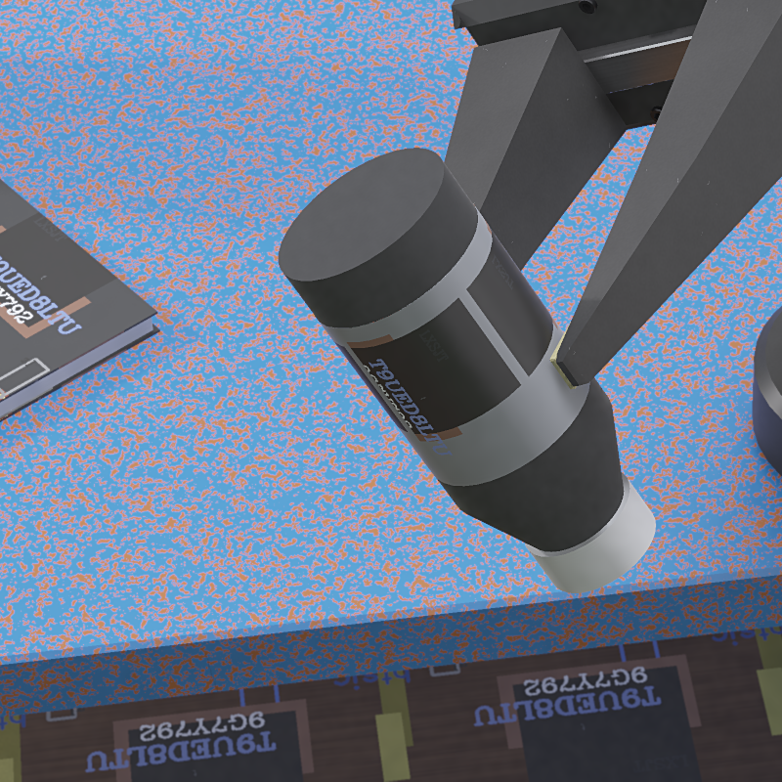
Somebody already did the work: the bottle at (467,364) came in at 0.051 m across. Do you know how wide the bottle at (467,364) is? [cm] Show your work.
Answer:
True size ≈ 5.1 cm (from the question)
No estimate is needed, so the answer is 5.1 cm.
